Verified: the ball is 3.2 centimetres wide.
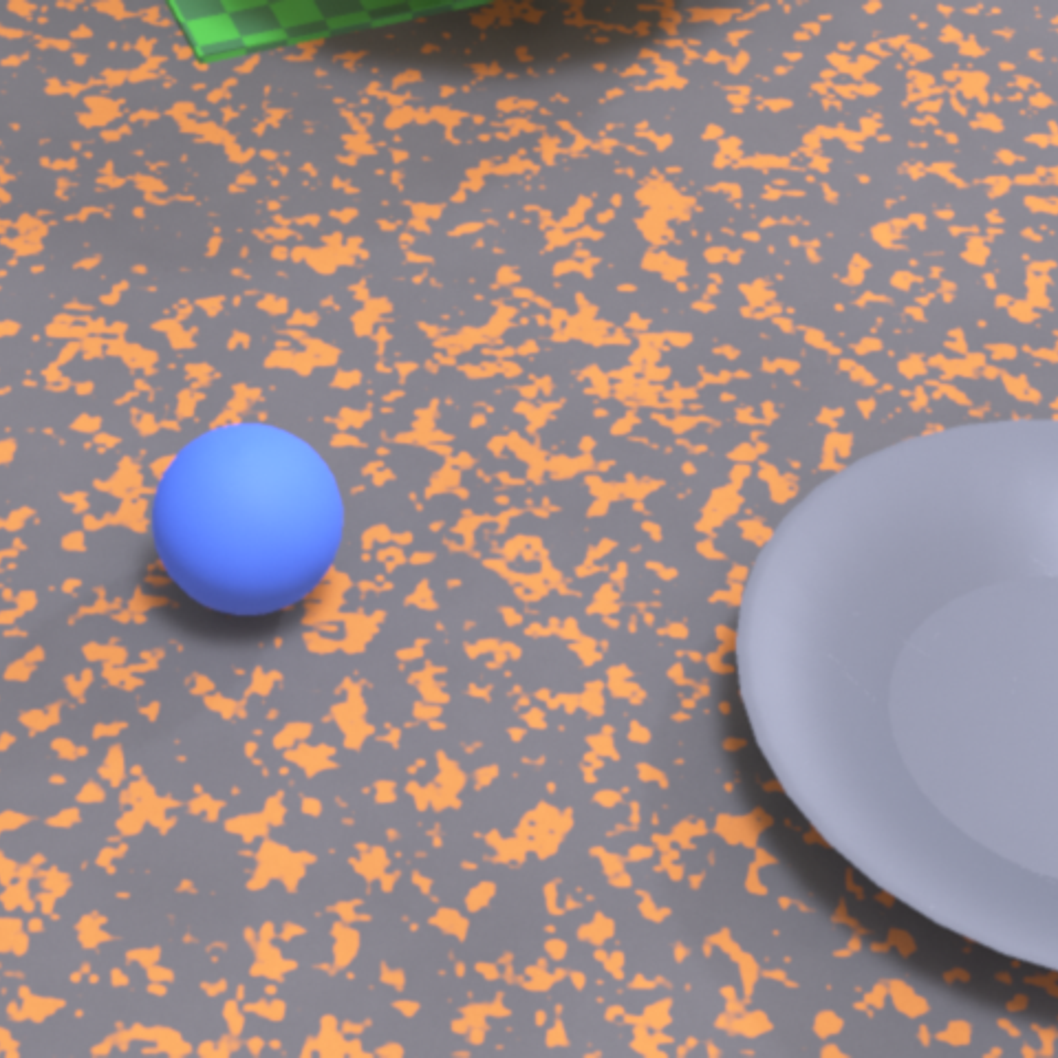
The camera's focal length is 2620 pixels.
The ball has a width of 3.2 centimetres.
